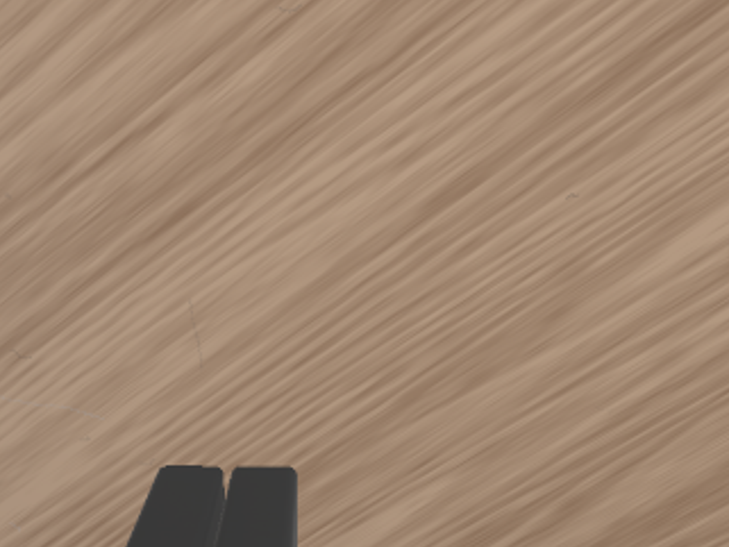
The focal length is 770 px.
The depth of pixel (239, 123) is 18.1 centimeters.
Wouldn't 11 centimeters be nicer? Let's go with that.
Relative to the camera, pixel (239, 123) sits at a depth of 18.1 centimeters.
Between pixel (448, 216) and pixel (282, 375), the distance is 5.8 centimeters.
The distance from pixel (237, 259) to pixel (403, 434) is 6.3 centimeters.
